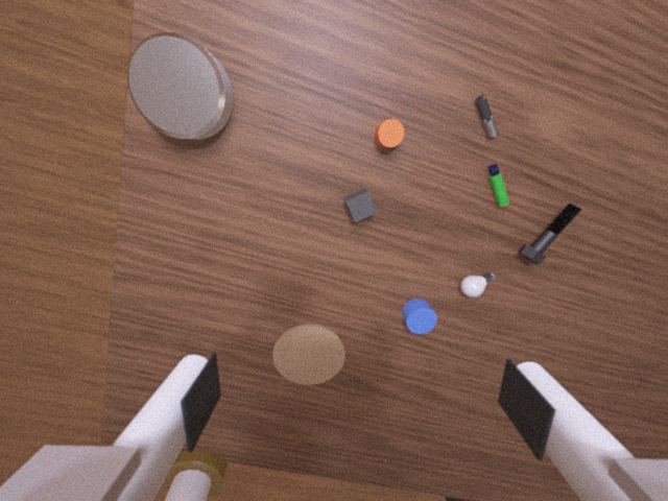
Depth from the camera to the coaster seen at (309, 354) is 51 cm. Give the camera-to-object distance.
51 cm
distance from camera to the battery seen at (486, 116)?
38.3 cm
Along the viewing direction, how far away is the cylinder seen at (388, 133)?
36.8 cm
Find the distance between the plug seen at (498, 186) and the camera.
41.5 cm
